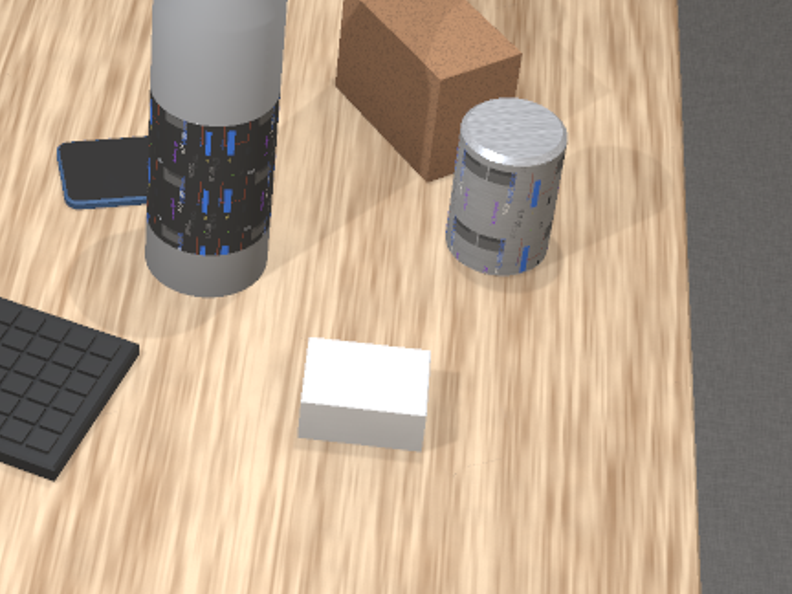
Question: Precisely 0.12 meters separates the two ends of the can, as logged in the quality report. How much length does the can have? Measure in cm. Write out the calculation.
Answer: Physical size: about 12.0 cm (given)
No estimate is needed, so the answer is 12.0 cm.
